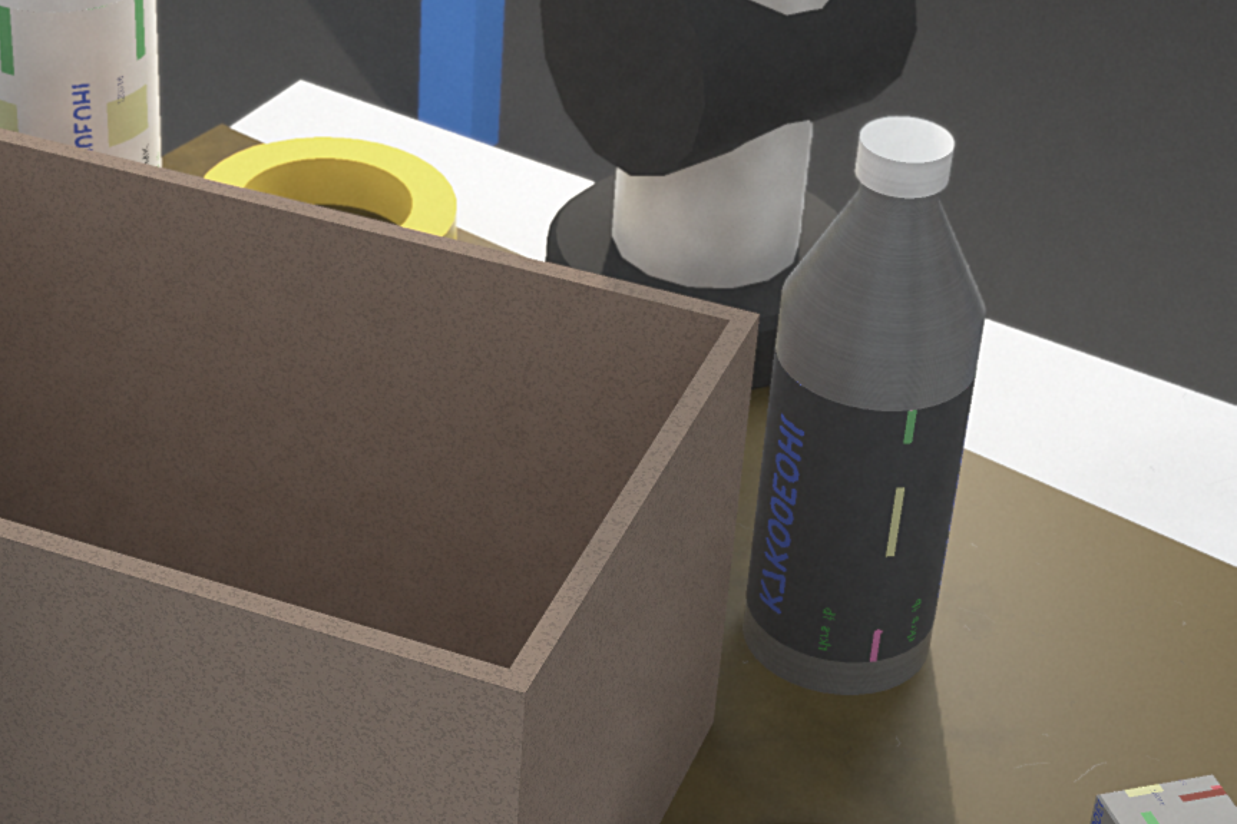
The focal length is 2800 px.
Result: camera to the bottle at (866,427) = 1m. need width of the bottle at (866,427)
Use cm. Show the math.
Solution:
Depth ~ 100.0 cm (as stated)
Edges: (770, 389), (968, 421)
Apparent size = sqrt((968 - 770)**2 + (421 - 389)**2) = 201 px
Physical size = depth * apparent size / focal length = 100.0 * 201 / 2800 = 7.2 cm
